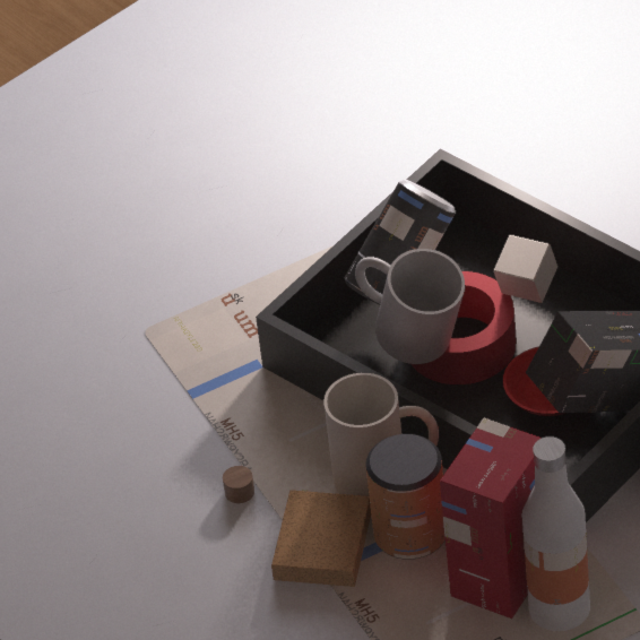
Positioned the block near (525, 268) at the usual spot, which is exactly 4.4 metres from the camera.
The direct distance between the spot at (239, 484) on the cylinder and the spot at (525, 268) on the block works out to 0.4 metres.
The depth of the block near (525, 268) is 4.4 metres.
